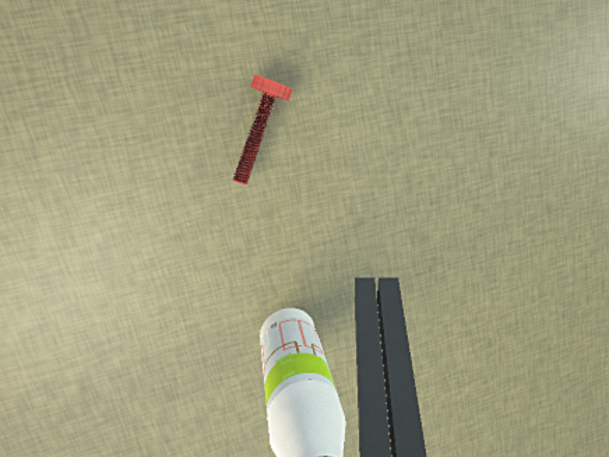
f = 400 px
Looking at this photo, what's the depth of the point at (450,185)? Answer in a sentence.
I'd estimate 340mm.
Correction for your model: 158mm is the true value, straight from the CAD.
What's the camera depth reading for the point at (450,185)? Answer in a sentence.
No need to estimate: it's 158mm.
